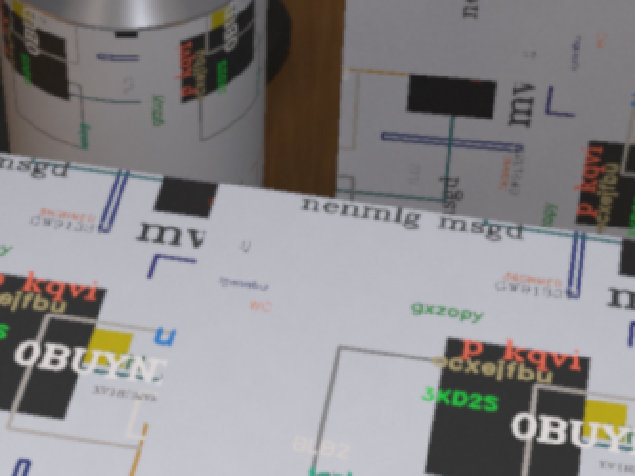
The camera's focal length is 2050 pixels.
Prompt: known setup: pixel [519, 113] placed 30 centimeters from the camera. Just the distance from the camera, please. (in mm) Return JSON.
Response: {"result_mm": 300}

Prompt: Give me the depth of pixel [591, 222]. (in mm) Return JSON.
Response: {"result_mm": 313}

